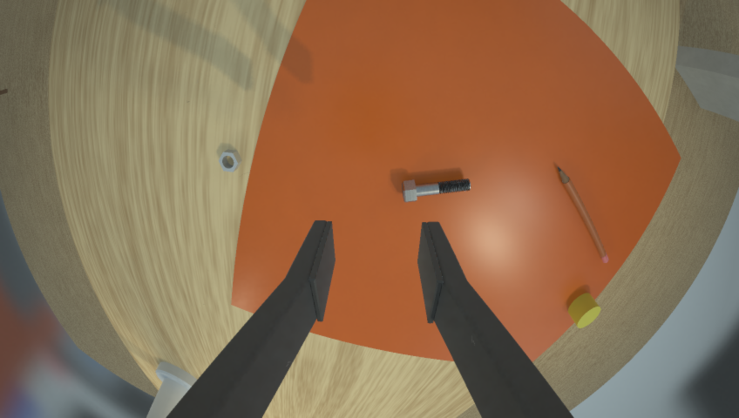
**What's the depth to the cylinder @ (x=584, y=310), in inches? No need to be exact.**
It's 8 inches away.

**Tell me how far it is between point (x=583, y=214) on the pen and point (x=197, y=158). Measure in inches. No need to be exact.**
Around 12 inches, point to point.

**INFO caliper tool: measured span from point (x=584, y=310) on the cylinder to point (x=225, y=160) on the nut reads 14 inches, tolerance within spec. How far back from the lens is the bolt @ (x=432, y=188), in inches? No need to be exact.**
6 inches from the camera.

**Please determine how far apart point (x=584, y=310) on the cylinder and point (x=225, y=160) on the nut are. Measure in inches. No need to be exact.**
The answer is 14 inches.

